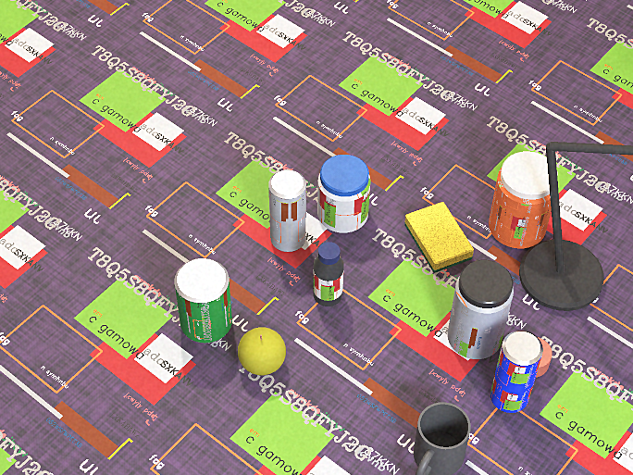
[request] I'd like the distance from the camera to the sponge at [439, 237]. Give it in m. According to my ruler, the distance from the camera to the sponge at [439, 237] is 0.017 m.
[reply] Roughly 1.85 m. The 0.017 m figure must have the wrong number or unit.
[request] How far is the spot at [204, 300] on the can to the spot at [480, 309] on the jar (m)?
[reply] Estimated: 0.37 m.
